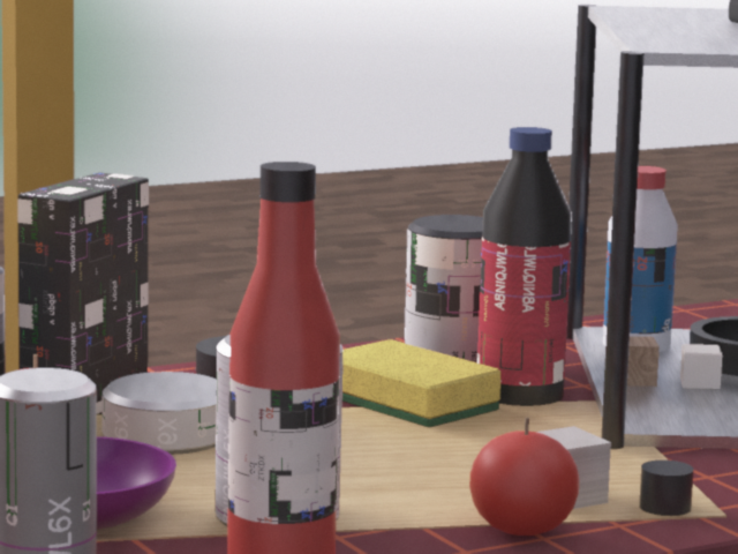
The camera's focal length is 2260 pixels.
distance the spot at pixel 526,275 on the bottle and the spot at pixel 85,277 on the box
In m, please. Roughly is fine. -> 0.3
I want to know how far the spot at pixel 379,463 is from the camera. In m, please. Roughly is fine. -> 1.5
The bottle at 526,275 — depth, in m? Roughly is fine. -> 1.6
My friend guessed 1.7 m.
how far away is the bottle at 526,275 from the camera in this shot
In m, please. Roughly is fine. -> 1.6
